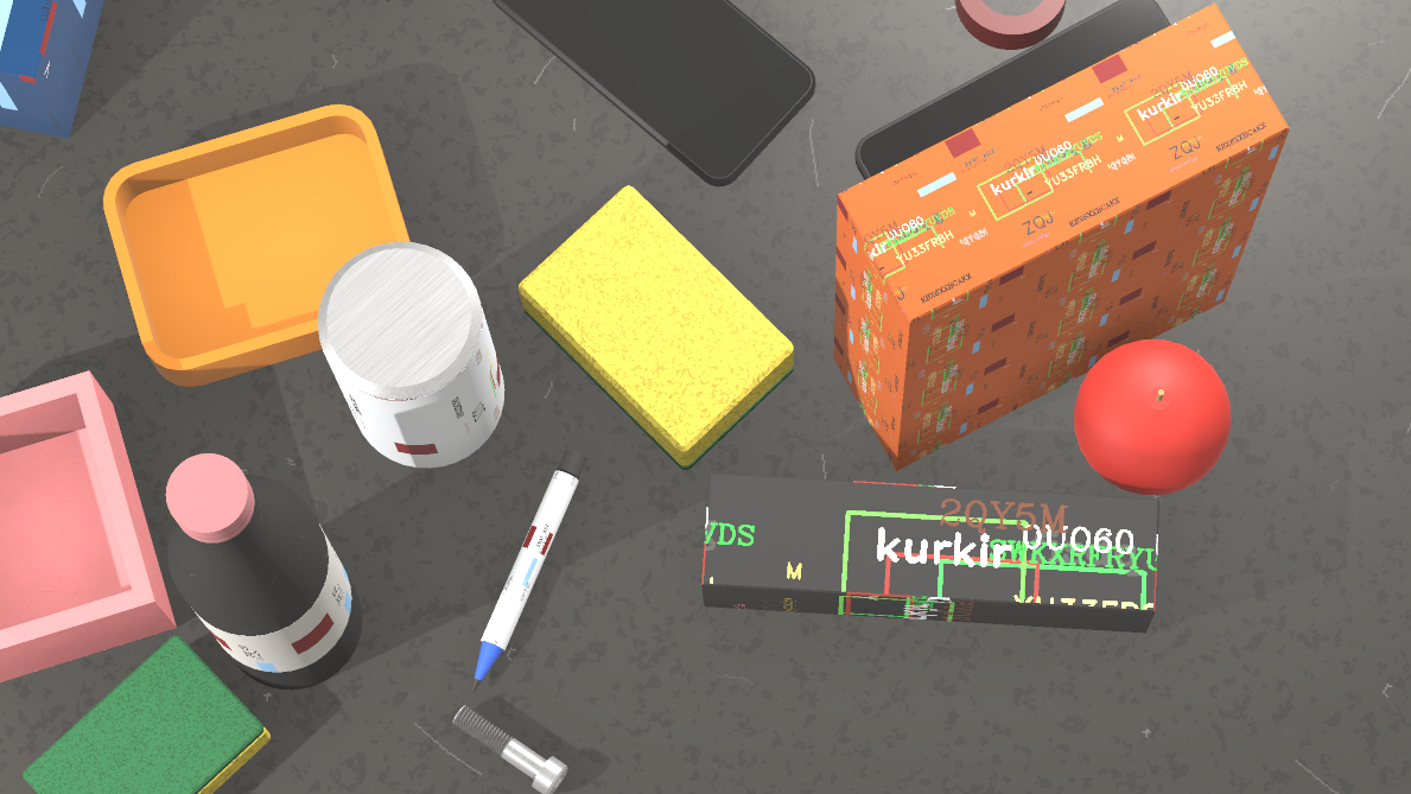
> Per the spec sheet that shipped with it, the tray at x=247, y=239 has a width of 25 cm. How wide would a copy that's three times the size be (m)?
It works out to 0.75m.
